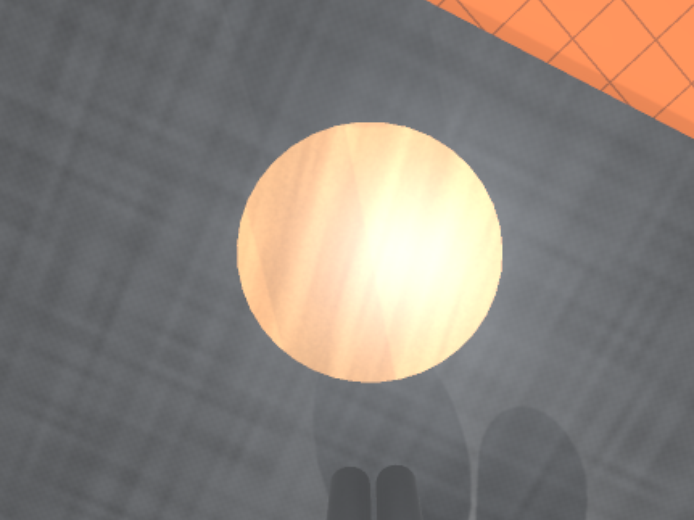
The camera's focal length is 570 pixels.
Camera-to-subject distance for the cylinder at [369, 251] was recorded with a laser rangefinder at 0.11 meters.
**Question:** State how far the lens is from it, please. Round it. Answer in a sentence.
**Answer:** The stated value is 0.11 meters.

